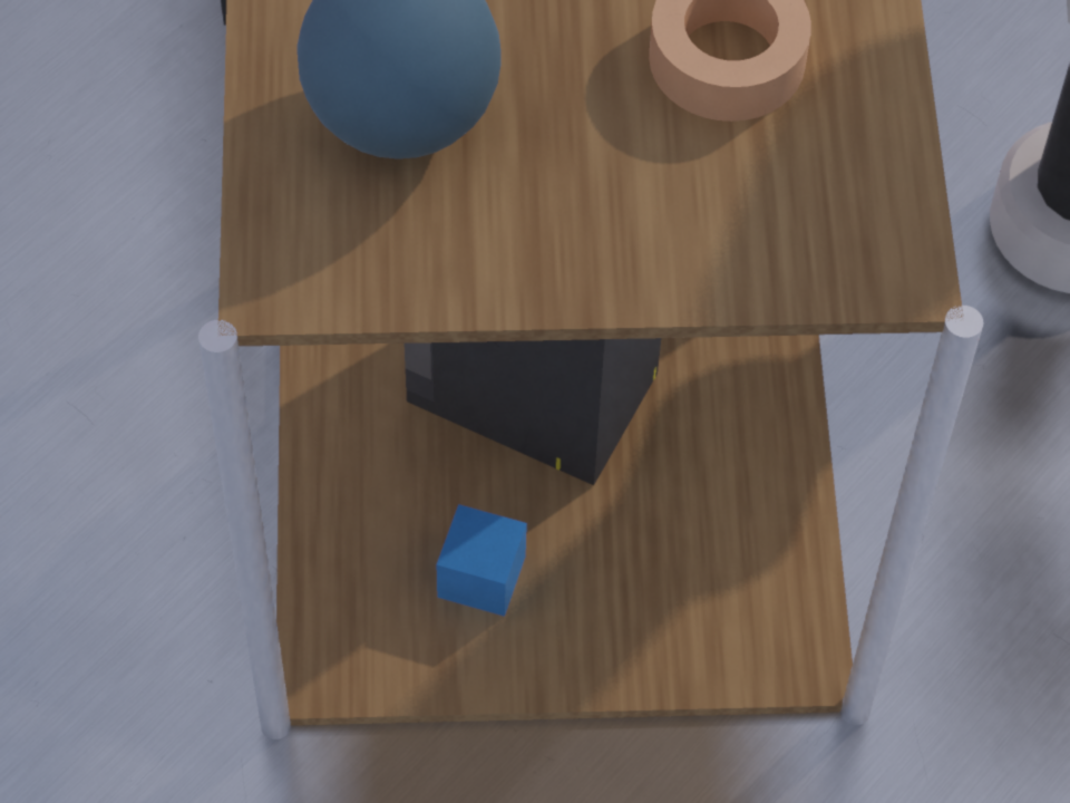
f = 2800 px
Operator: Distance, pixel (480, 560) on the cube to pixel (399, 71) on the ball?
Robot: approximately 324 mm
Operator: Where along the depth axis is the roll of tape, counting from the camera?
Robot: approximately 930 mm
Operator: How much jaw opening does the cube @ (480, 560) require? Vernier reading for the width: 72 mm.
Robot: 72 mm
